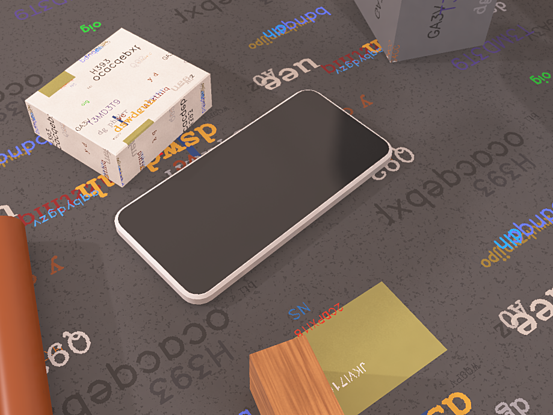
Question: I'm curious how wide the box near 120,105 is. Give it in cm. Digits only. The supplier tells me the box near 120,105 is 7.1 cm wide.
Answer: 7.1

